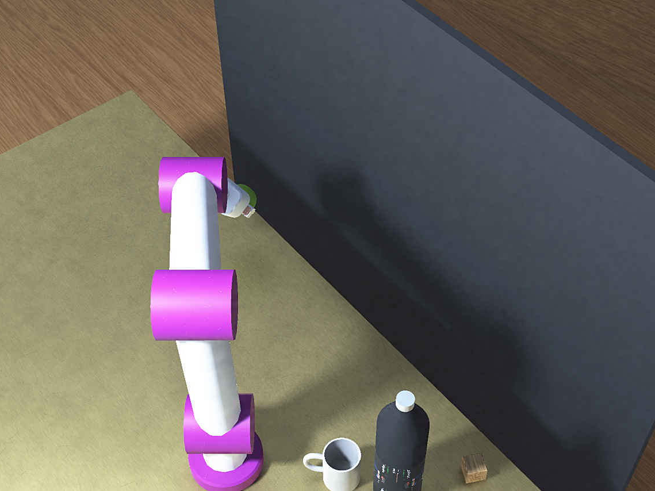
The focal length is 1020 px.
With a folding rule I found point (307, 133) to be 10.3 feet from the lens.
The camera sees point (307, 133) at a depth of 10.3 feet.
